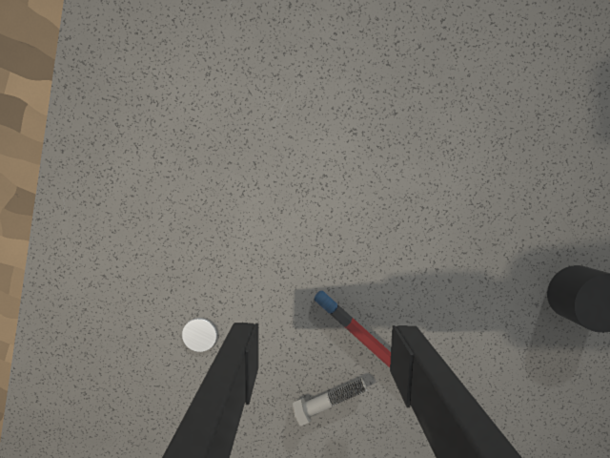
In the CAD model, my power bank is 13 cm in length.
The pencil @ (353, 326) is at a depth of 18.1 cm.
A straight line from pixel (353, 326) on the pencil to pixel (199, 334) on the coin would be 8.8 cm long.
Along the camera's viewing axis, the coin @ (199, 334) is 18.8 cm out.
